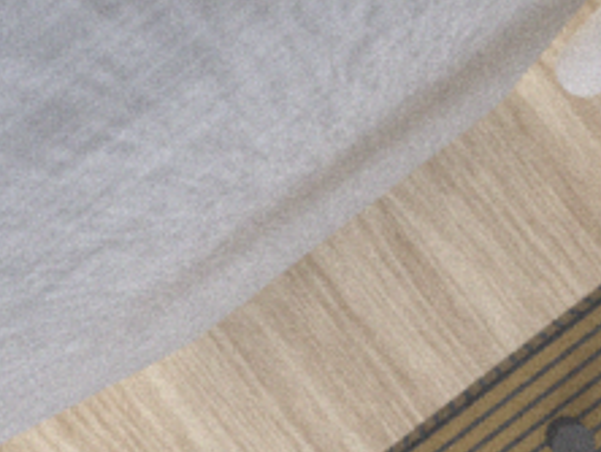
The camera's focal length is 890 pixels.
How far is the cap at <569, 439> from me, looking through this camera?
approximately 39.6 centimeters
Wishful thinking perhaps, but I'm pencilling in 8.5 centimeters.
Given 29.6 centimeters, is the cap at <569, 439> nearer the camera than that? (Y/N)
N
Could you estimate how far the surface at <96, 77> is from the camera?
approximately 17.6 centimeters
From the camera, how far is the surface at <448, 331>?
approximately 134.5 centimeters
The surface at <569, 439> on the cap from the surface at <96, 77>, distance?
approximately 30.1 centimeters
